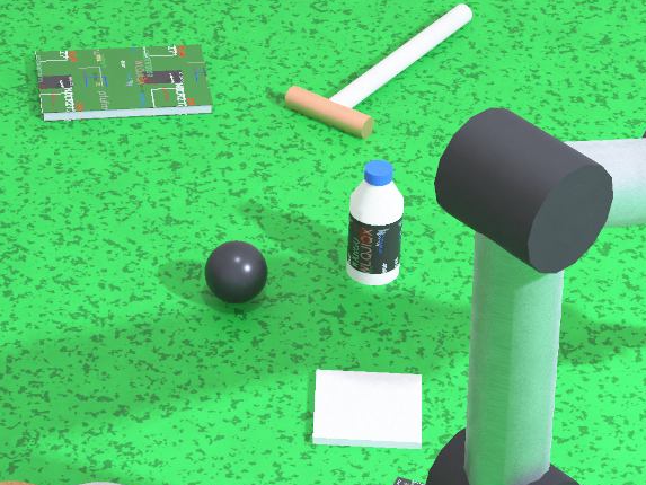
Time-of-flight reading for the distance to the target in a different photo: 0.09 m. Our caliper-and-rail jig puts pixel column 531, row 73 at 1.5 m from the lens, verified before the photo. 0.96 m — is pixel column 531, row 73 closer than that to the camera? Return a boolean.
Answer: False
